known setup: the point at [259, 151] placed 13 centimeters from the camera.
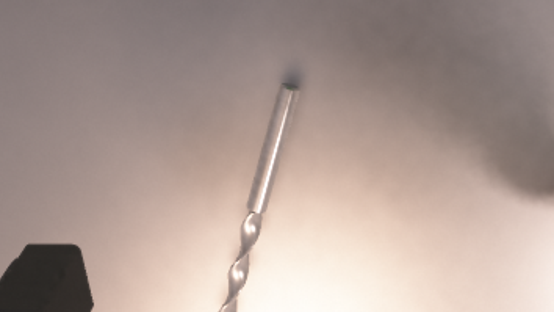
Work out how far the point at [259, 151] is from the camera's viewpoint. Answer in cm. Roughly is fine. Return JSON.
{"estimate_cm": 13}

